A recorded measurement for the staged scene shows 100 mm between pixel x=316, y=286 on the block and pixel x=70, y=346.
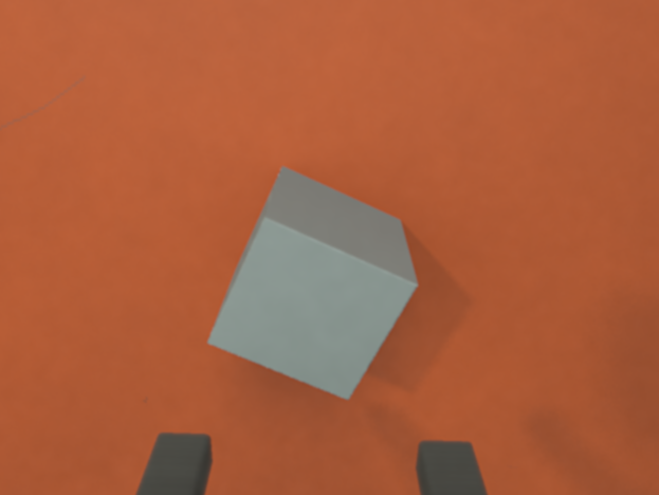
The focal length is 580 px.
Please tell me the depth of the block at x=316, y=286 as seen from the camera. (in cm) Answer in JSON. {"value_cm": 12.6}
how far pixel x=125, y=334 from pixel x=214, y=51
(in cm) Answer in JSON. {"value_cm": 9.1}
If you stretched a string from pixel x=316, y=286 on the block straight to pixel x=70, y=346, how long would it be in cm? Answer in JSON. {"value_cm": 10}
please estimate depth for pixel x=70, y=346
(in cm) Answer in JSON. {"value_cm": 18.2}
